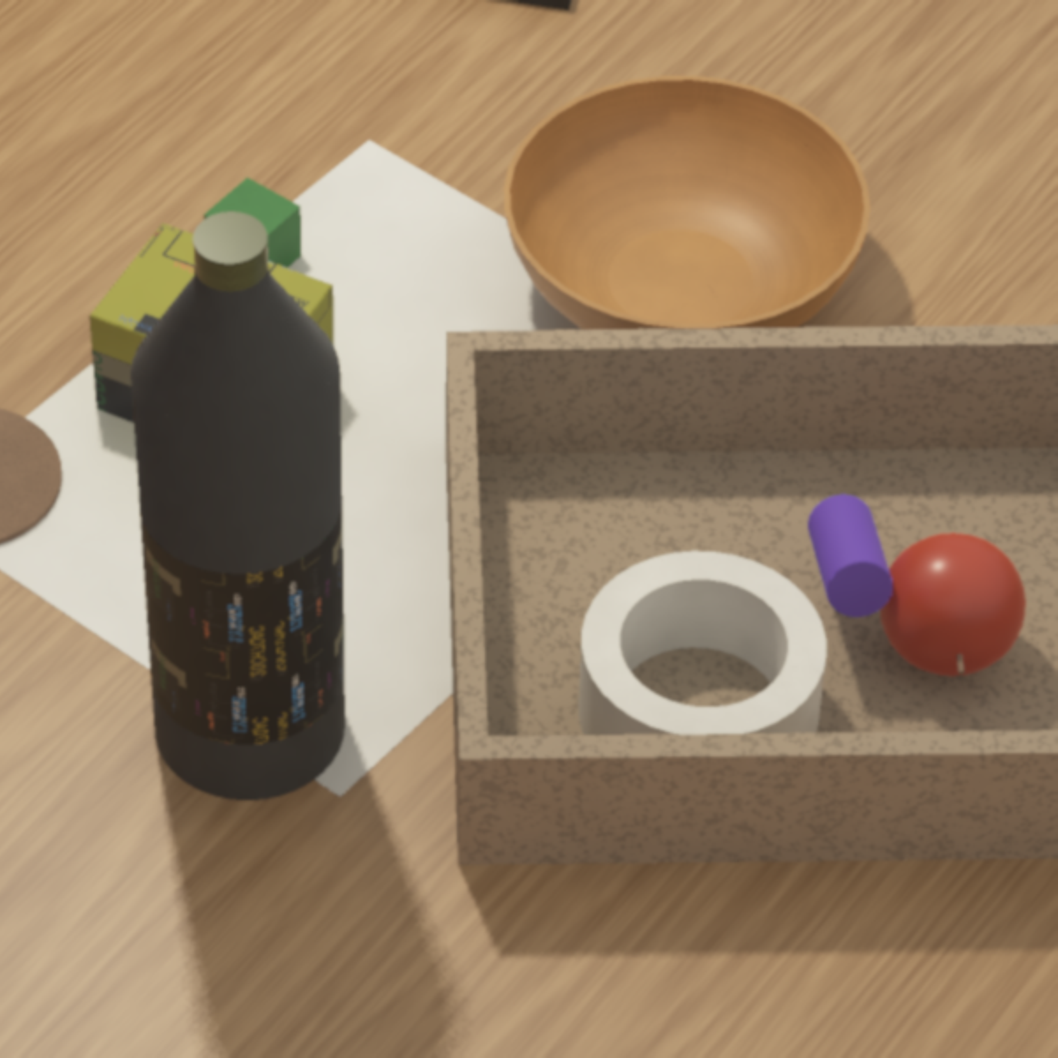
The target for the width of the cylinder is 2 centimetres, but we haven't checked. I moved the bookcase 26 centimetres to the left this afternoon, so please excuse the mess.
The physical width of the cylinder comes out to 3 centimetres.
